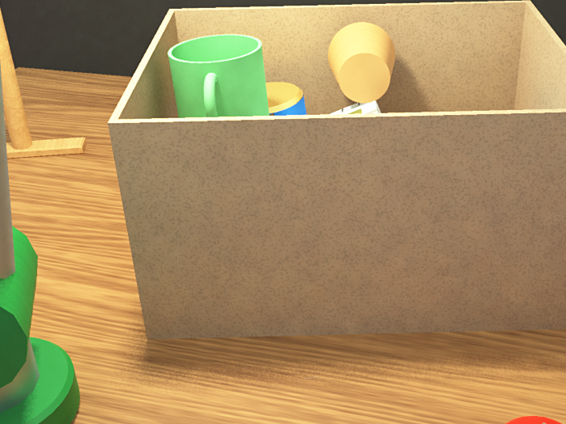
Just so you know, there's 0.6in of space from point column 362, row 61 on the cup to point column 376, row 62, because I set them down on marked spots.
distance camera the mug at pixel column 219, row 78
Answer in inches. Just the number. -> 29.9
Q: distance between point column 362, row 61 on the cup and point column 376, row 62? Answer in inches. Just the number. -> 0.6
